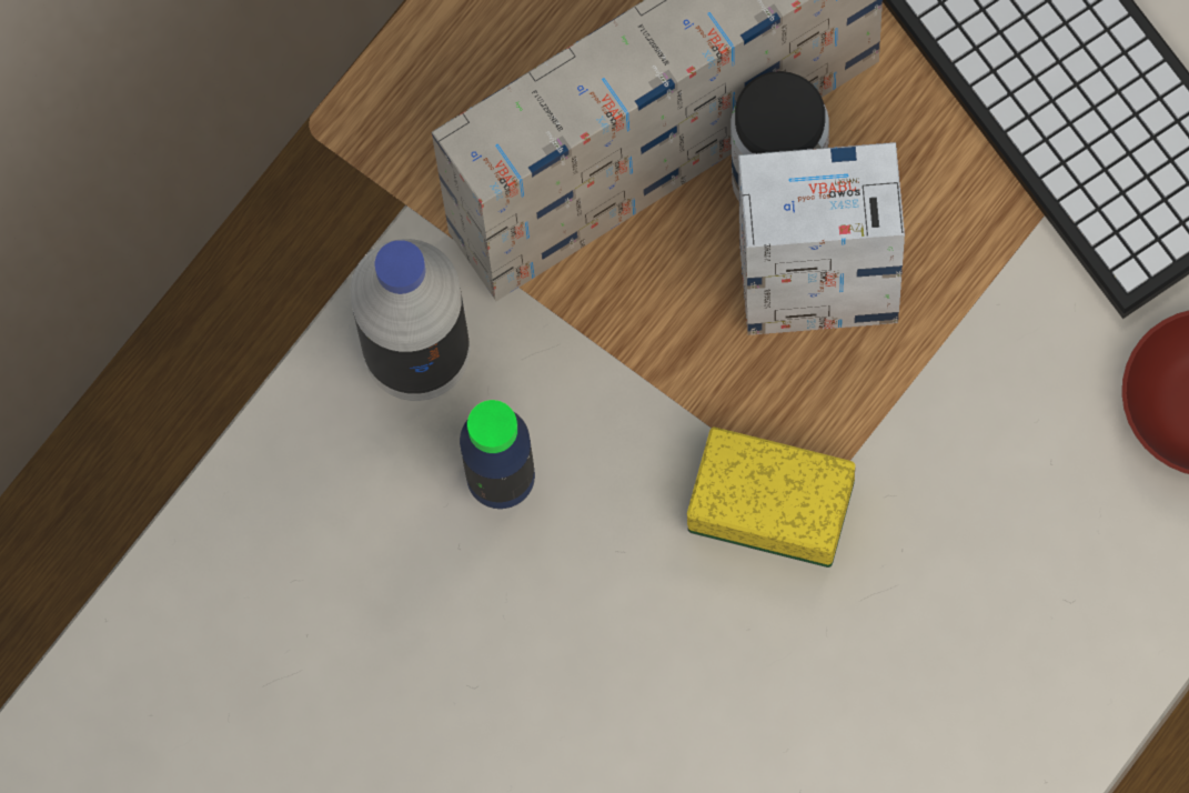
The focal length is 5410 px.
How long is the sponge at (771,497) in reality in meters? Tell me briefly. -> The span of the sponge at (771,497) along its longest direction is 0.1 m.
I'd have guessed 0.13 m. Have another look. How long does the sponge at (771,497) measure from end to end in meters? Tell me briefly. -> The overall length of the sponge at (771,497) works out to 0.1 m.
